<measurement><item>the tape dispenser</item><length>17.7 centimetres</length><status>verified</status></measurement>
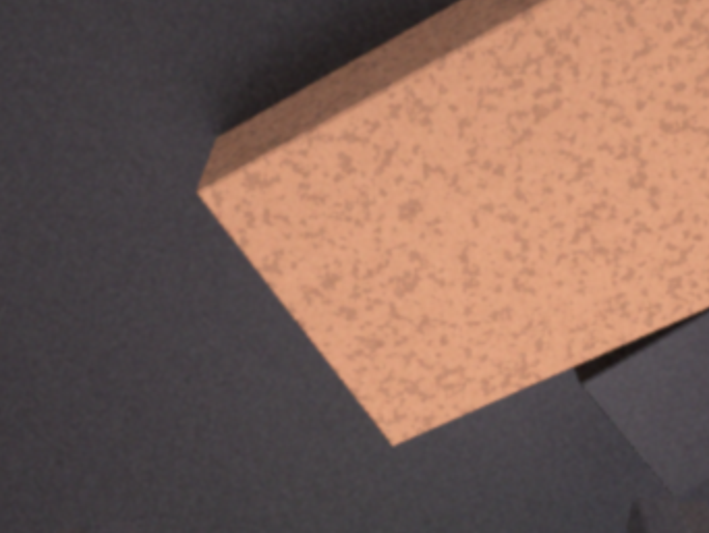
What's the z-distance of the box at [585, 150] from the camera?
Roughly 19.3 centimetres from the viewpoint.

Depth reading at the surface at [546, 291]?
21.5 centimetres.

